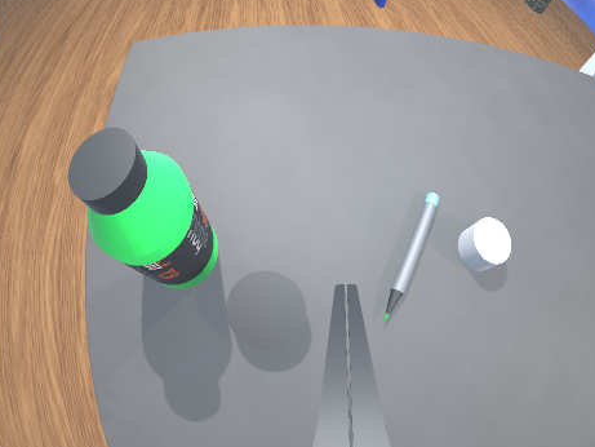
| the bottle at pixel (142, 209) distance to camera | 0.107 m |
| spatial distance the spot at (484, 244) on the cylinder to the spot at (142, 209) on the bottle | 0.204 m |
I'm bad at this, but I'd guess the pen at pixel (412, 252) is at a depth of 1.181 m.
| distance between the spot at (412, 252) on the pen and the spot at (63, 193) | 1.117 m |
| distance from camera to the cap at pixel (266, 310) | 0.167 m |
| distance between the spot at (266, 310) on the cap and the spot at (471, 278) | 0.15 m |
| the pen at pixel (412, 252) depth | 0.193 m |
